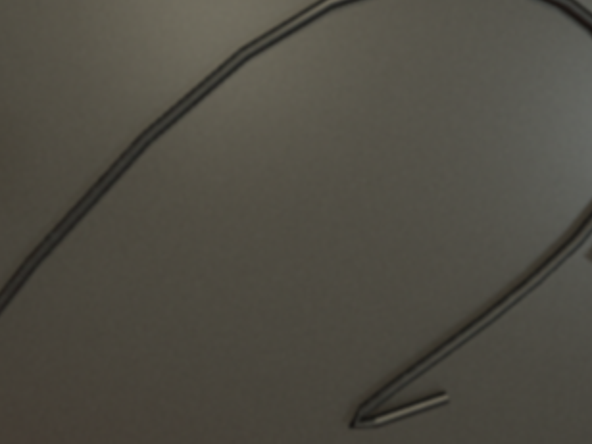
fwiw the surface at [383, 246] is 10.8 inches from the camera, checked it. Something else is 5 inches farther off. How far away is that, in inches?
15.8 inches.
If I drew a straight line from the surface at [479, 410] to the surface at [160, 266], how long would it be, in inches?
4.6 inches.
